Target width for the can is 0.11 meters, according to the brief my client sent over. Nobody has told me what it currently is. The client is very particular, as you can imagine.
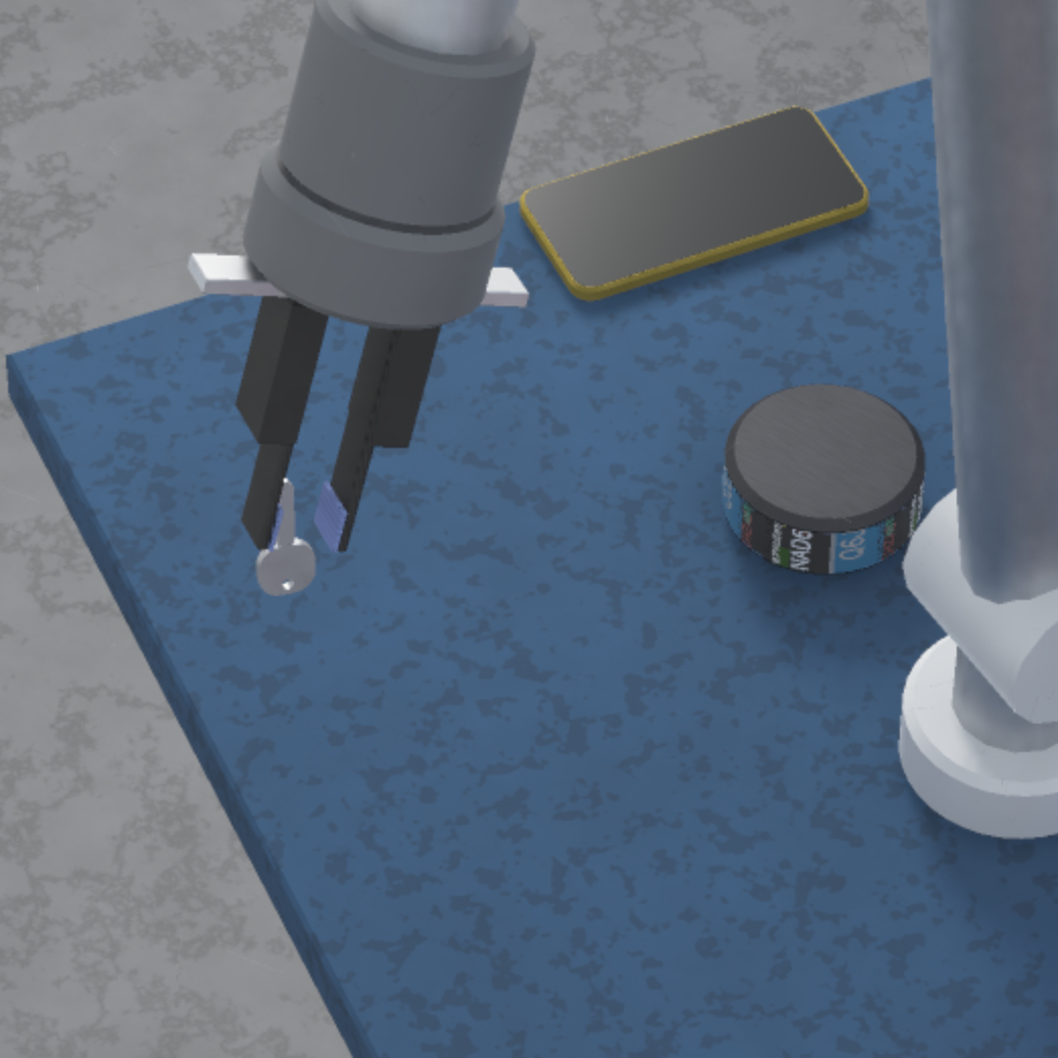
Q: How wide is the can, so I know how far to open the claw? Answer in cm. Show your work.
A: Depth ≈ 239.9 cm
Edges: (725, 474), (923, 485)
Apparent span = √((923 − 725)² + (485 − 474)²) = 198 px
Focal length ≈ 5710 px
True span = depth × apparent span / focal length = 239.9 × 198 / 5710 = 8.3 cm
